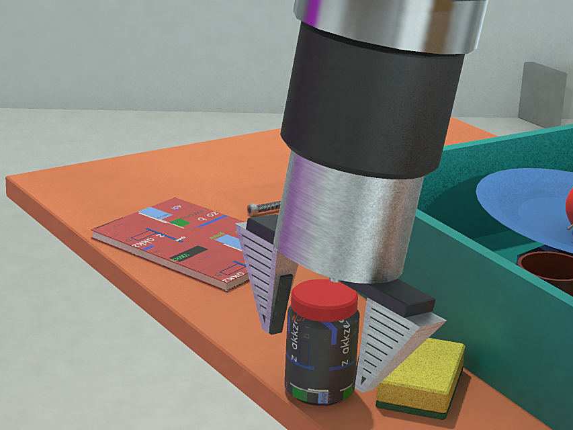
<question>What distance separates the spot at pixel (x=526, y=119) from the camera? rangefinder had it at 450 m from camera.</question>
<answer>It looks closer to 450.1 centimetres, so I'd double-check that 450 m.</answer>
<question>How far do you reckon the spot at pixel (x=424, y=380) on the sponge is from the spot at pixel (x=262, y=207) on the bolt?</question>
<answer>46.3 centimetres.</answer>
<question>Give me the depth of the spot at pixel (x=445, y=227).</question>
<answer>117.5 centimetres.</answer>
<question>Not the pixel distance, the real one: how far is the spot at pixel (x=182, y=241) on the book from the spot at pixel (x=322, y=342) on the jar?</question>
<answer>36.7 centimetres.</answer>
